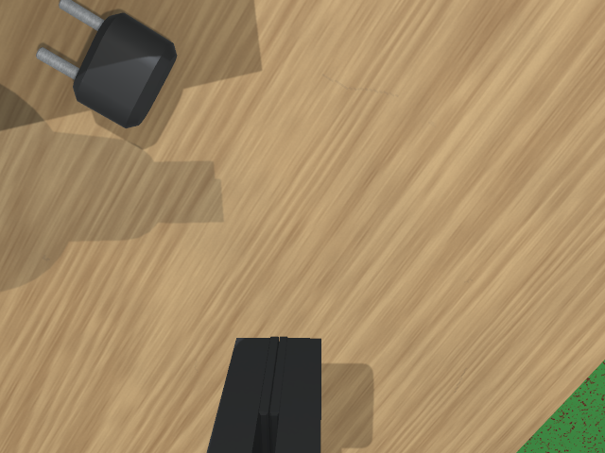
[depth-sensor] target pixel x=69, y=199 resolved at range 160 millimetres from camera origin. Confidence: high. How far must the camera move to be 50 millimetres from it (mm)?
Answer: 110 millimetres.
